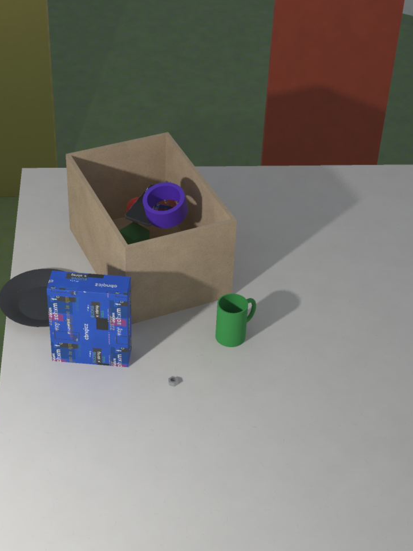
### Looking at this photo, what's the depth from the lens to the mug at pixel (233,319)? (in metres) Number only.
2.29

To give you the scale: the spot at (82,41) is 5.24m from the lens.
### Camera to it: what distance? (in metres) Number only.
5.24

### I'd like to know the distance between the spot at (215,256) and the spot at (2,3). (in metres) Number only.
1.78

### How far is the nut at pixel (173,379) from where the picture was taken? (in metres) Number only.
2.25

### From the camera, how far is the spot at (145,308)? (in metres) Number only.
2.37

